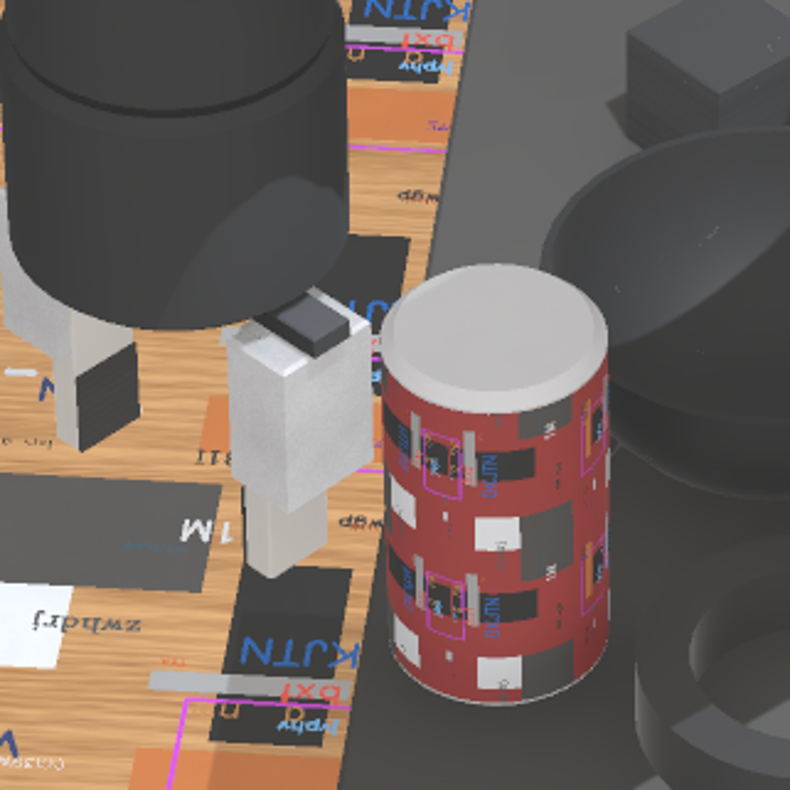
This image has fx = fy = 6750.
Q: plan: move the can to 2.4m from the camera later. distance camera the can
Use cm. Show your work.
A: Actual span: about 6.4 cm
Endpoints: (383, 485), (605, 483)
Apparent span = sqrt((605 - 383)^2 + (485 - 483)^2) = 222 px
Distance from the camera = focal length * actual span / apparent span = 6750 * 6.4 / 222 = 194.6 cm
